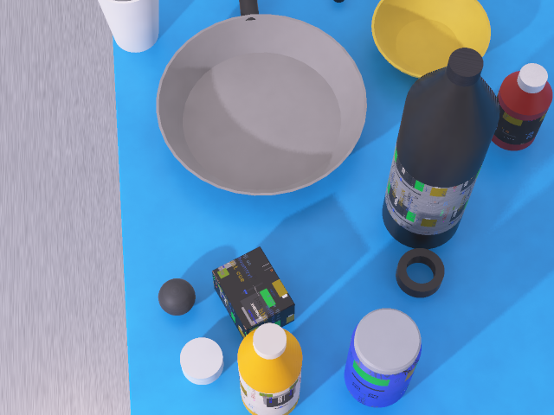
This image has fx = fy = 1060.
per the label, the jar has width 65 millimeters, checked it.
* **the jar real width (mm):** 65
